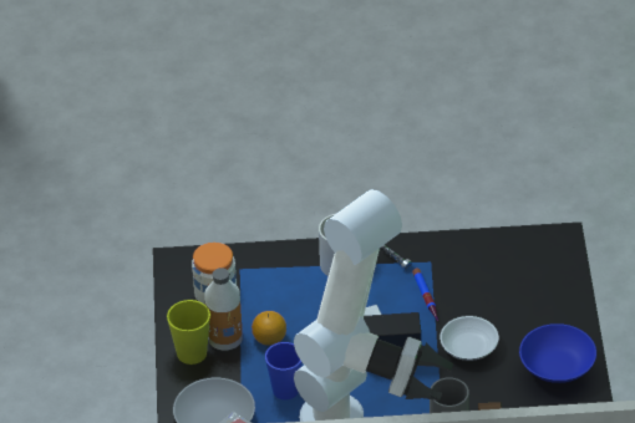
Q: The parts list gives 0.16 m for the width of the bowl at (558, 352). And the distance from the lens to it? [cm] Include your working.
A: Actual size = 16.0 cm (from the question)
Endpoints: (519, 353), (595, 353)
Apparent size = 595 - 519 = 76 px
Focal length ≈ 2880 px
Distance from the camera = focal length * actual size / apparent size = 2880 * 16.0 / 76 = 606.3 cm
